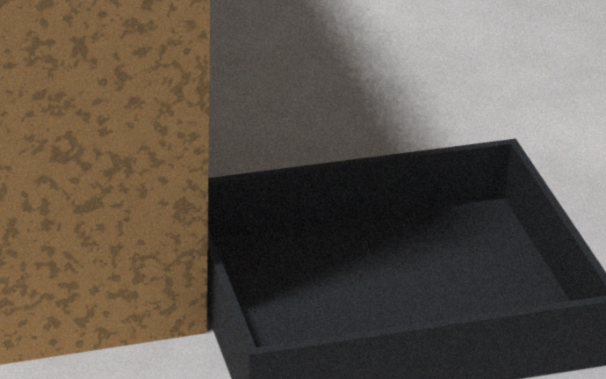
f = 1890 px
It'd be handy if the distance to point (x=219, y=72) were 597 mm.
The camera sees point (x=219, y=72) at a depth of 685 mm.
